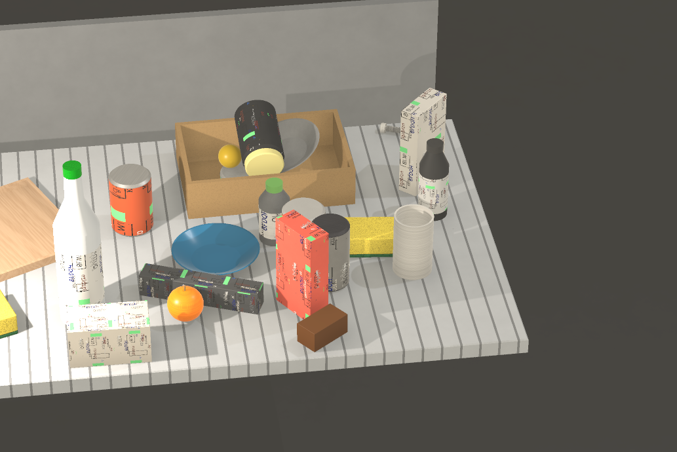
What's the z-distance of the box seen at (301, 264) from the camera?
Approx. 3.66 m

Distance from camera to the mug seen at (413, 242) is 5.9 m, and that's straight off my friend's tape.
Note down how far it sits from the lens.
5.9 m

